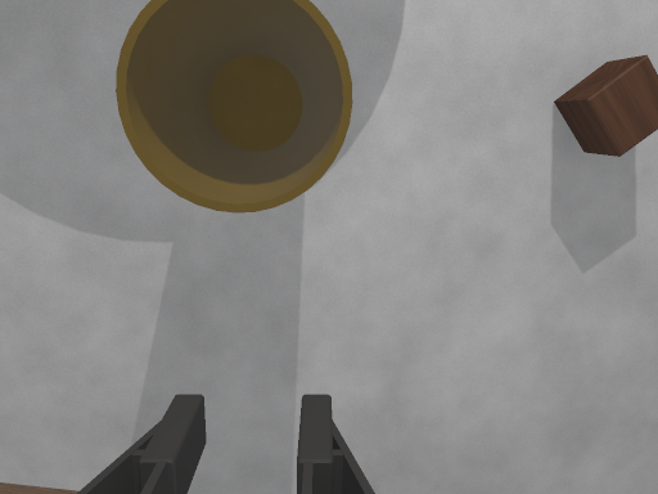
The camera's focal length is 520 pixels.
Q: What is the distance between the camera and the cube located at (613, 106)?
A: The depth is 9.1in.
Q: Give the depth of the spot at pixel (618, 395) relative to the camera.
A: Around 12in.
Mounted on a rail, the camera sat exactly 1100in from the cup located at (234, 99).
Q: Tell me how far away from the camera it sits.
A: It looks closer to 9.6in, so I'd double-check that 1100in.
